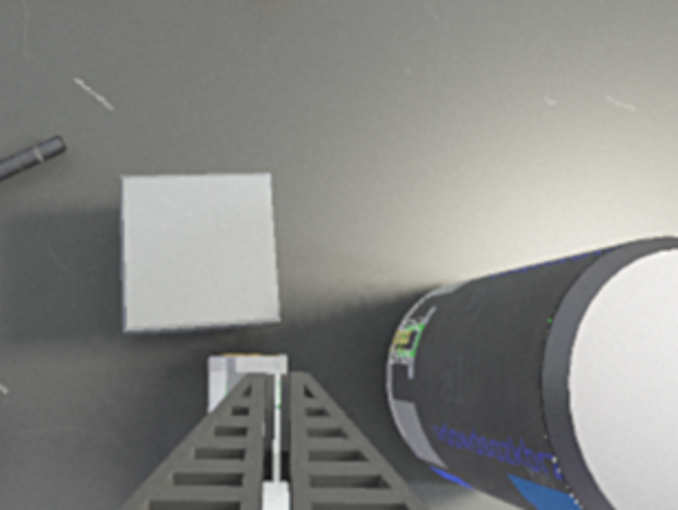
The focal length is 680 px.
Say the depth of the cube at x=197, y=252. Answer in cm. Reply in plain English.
The depth of the cube at x=197, y=252 is 19.9 centimetres.
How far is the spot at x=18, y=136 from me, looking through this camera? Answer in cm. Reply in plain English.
Measured from the camera, the spot at x=18, y=136 is 23.2 centimetres away.
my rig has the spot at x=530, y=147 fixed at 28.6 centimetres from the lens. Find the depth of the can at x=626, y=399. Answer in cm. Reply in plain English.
The range from the camera to the can at x=626, y=399 is 15.5 centimetres.
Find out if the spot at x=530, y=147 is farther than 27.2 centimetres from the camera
yes
